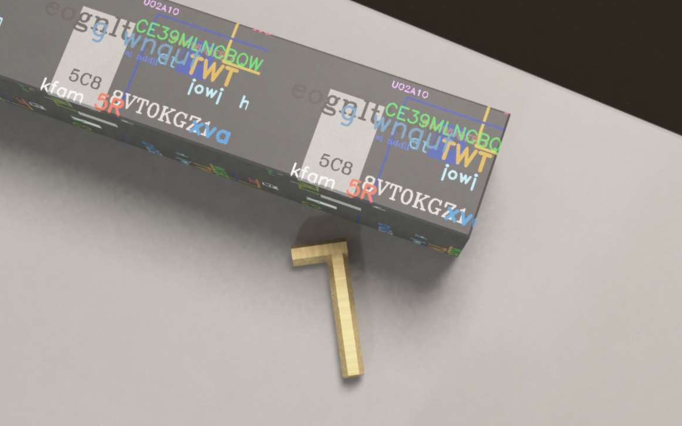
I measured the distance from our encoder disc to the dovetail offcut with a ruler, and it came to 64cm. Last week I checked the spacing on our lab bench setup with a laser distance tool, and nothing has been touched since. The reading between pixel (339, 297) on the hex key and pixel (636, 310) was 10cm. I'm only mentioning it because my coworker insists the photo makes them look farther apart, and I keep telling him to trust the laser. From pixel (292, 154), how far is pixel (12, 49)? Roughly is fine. 10cm.
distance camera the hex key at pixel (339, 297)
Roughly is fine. 37cm.
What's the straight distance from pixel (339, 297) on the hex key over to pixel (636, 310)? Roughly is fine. 10cm.
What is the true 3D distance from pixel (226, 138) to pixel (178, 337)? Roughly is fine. 7cm.
